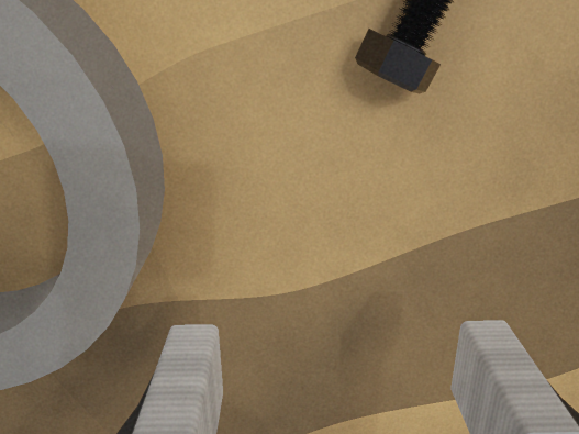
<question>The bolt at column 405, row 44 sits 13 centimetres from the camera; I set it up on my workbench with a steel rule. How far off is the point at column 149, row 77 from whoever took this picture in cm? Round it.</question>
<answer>15 centimetres</answer>
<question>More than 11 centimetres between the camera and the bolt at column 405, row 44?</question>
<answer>yes</answer>
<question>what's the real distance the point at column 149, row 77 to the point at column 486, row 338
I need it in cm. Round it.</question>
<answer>12 centimetres</answer>
